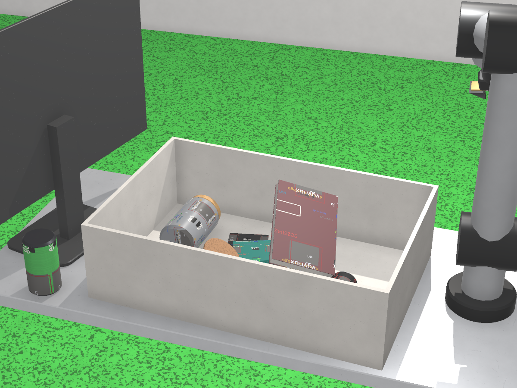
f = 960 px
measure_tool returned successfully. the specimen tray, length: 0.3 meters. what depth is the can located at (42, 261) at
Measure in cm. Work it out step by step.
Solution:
Real size ≈ 13.3 cm
Edge pixels: (37, 229), (46, 295)
Size in the image = √((46 − 37)² + (295 − 229)²) = 67 px
Distance from the camera = focal length × real size / size in the image = 960 × 13.3 / 67 = 190.6 cm
